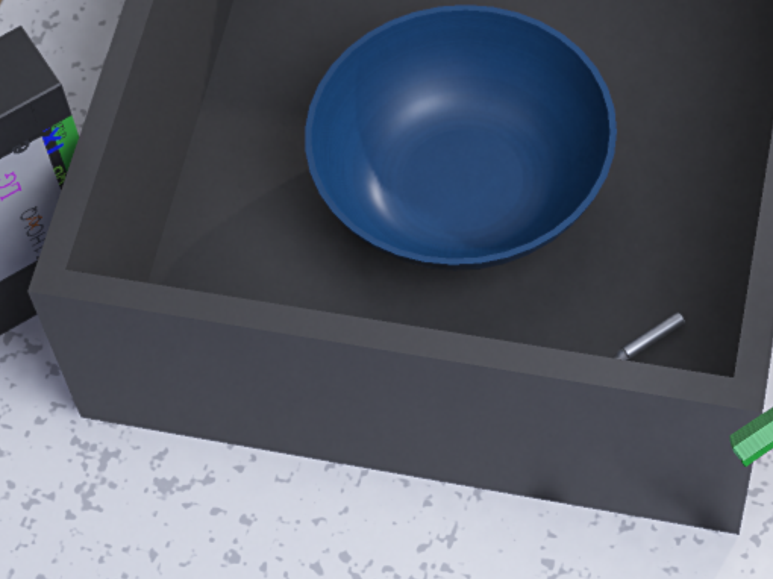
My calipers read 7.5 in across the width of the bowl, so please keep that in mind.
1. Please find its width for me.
7.5 in.
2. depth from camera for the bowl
About 57.4 in.
